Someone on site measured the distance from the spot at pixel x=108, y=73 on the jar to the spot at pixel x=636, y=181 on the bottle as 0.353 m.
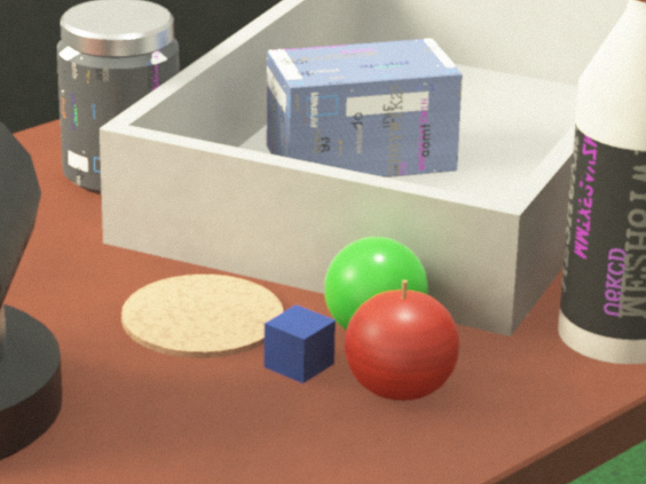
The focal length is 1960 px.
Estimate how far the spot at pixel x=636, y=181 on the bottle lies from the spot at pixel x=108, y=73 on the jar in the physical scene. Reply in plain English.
Straight line: 0.353 m.
